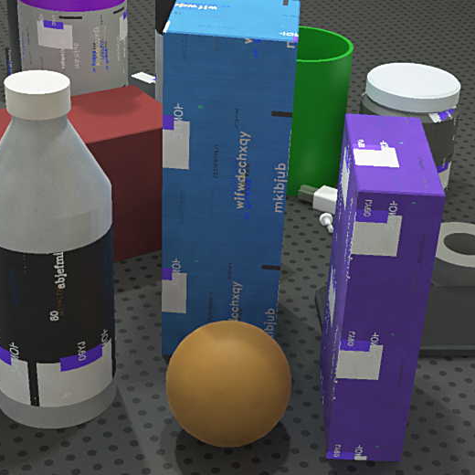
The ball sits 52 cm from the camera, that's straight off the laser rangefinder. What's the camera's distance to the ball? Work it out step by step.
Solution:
Distance from the camera = 52.0 cm (from the question)
Answer: 52.0 cm
